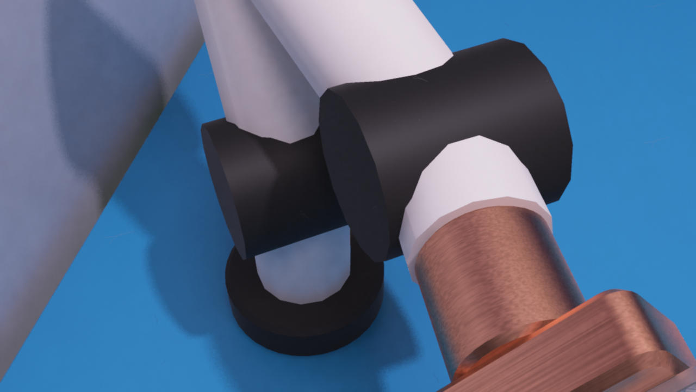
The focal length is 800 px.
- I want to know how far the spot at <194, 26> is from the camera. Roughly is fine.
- 35 inches.
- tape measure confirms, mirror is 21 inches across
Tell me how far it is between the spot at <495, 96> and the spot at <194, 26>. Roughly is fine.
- 22 inches.
